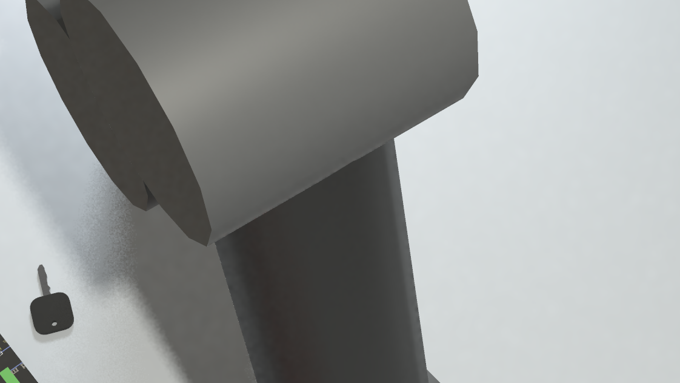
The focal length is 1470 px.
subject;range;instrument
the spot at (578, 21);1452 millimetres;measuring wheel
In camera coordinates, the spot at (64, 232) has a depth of 1330 millimetres.
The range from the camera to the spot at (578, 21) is 1452 millimetres.
